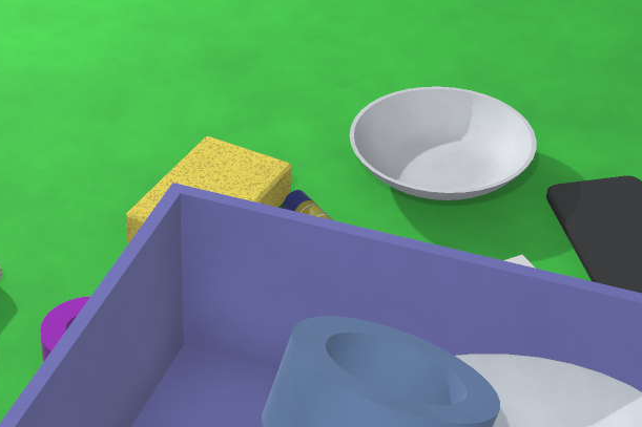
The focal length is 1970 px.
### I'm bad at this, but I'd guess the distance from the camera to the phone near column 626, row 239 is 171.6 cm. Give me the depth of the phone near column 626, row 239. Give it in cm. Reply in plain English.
130.5 cm.

